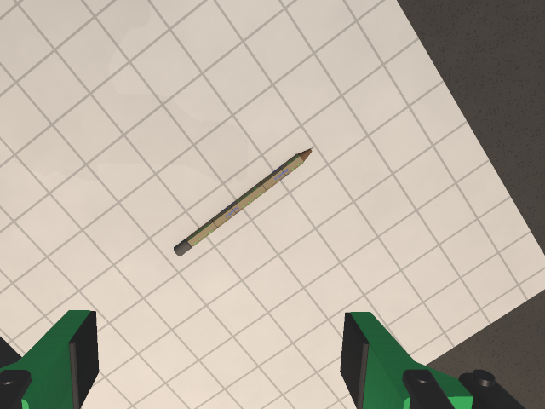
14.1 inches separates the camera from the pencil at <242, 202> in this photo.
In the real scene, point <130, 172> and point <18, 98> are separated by 4.3 inches, point to point.
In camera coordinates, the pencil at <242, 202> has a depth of 14.1 inches.
